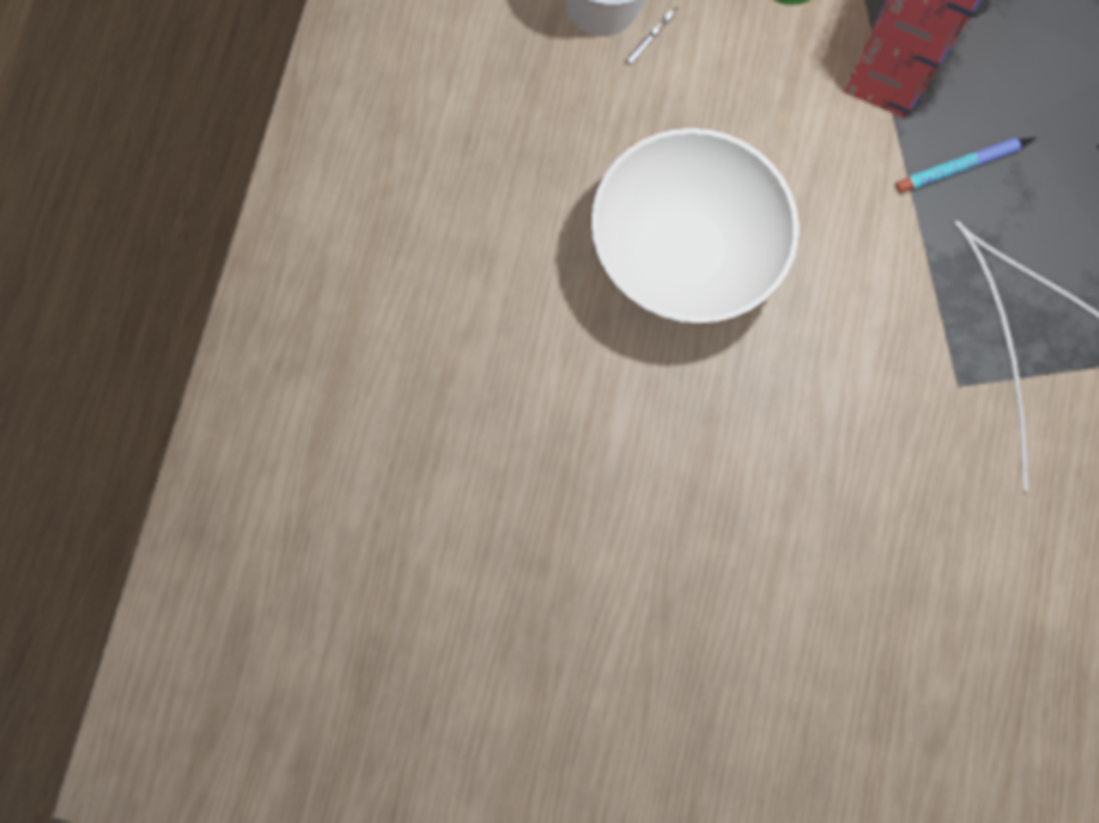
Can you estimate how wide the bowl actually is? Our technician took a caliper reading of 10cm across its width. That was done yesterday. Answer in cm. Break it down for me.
Physical span = 10.0 cm (your figure)
Answer: 10.0 cm
